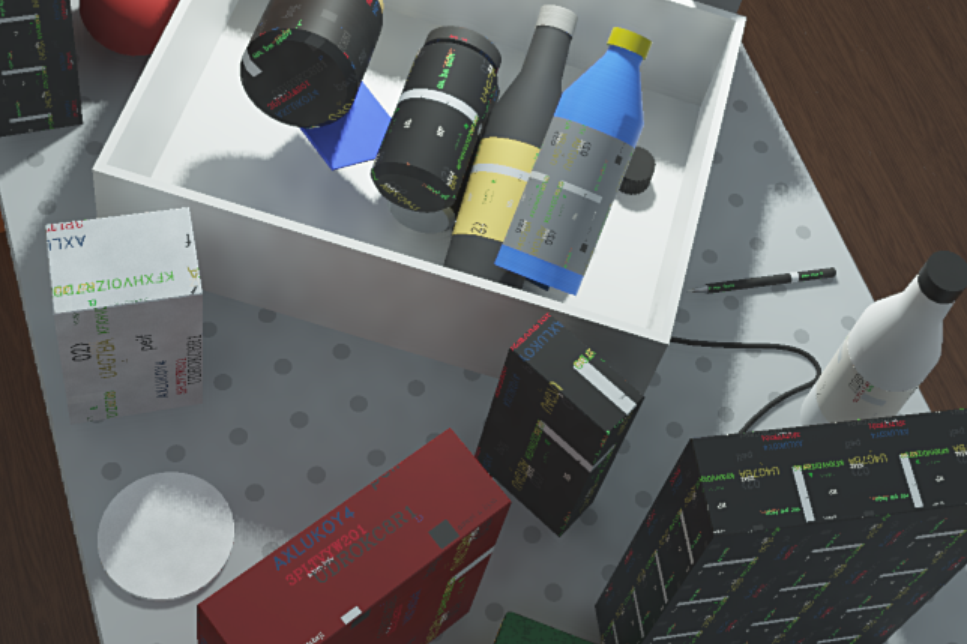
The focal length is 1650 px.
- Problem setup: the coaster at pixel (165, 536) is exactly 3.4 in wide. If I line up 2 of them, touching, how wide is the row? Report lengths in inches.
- 6.8 in
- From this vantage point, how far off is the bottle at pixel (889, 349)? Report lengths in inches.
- 44 in
